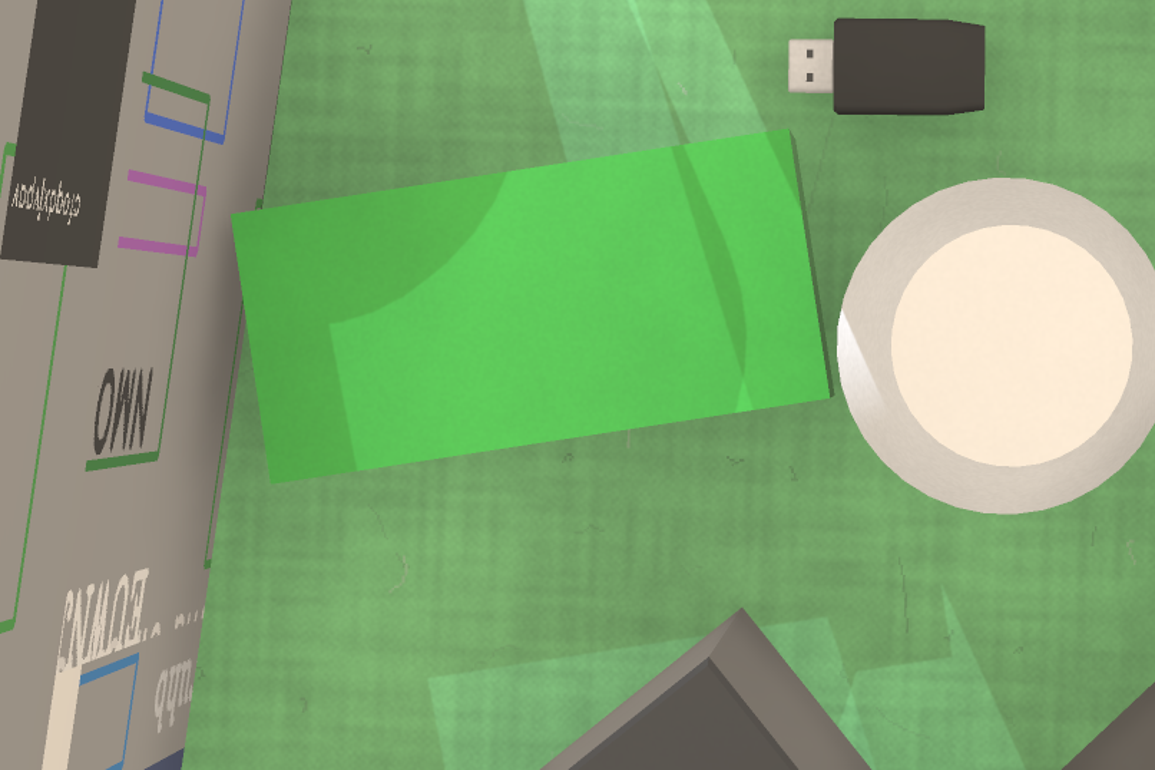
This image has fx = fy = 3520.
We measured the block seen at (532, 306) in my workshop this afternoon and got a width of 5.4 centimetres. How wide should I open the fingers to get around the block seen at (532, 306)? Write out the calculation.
Real size ≈ 5.4 cm (given)
Answer: 5.4 cm
